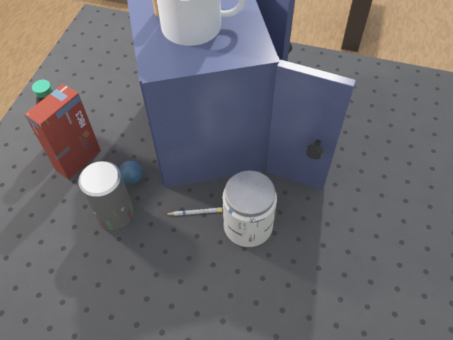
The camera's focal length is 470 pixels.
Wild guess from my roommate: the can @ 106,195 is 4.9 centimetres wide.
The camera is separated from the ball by 84.9 centimetres.
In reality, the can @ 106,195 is 6.2 centimetres wide.
